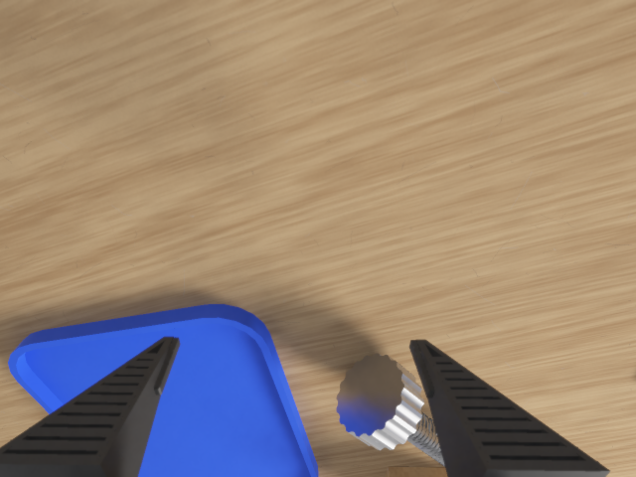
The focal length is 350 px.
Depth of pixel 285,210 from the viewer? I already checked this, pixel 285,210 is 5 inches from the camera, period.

5 inches

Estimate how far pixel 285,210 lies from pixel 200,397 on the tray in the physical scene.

4.6 inches

